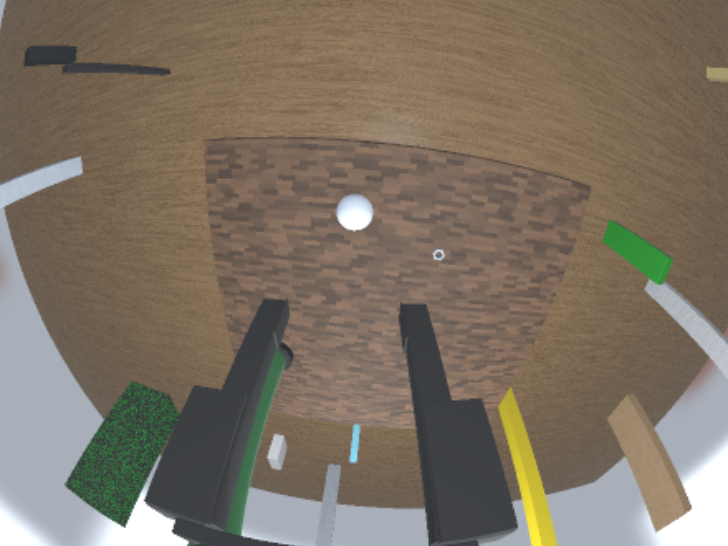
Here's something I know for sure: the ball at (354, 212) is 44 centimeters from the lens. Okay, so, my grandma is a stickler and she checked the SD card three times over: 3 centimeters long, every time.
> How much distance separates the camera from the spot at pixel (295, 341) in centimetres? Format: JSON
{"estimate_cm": 64.8}
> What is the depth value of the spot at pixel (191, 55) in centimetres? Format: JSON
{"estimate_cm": 108}
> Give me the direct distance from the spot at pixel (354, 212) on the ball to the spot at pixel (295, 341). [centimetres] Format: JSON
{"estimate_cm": 35.1}
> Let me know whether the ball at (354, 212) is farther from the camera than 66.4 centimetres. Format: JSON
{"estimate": false}
